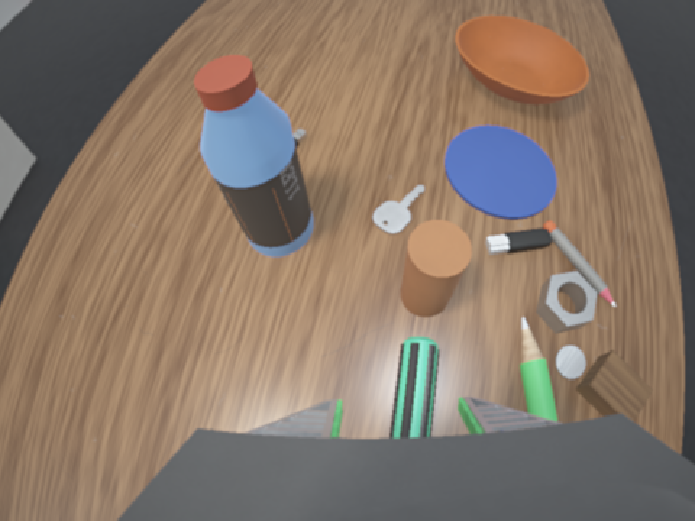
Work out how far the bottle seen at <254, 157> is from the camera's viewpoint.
approx. 19.9 cm
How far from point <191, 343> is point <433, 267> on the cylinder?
approx. 18.1 cm
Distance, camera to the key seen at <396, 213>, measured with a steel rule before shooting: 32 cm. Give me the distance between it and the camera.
32 cm
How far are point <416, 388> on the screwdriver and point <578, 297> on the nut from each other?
approx. 15 cm
